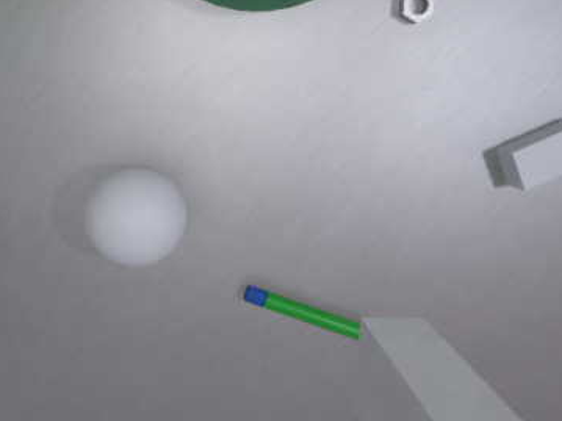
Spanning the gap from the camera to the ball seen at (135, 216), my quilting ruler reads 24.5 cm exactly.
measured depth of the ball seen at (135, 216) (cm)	24.5
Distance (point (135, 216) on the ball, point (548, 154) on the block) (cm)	20.4
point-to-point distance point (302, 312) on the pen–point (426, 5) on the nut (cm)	16.6
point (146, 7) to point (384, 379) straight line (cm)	23.3
